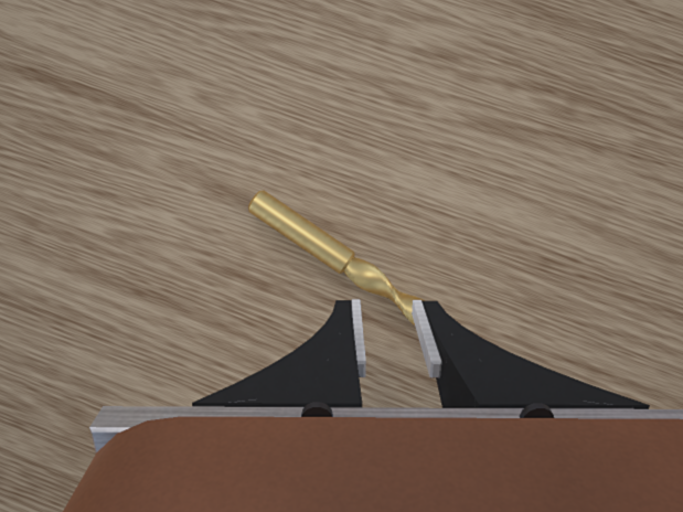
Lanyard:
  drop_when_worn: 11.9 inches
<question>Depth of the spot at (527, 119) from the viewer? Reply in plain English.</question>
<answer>It's 9.4 inches away.</answer>
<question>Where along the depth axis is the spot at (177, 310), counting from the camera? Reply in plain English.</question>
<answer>Approximately 9 inches.</answer>
